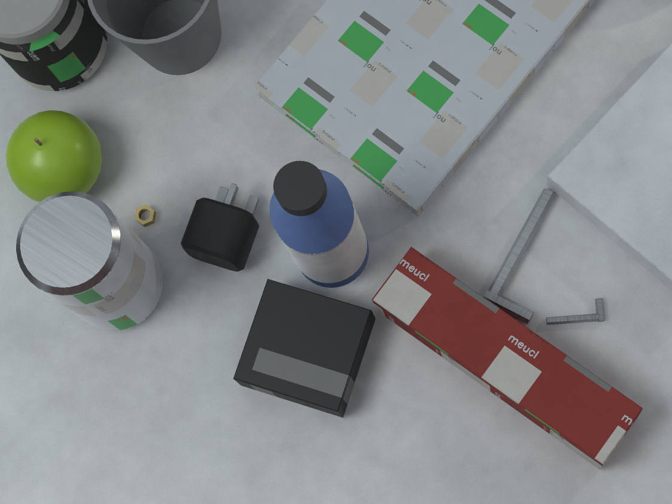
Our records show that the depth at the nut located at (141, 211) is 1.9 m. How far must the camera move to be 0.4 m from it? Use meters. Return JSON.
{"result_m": 1.5}

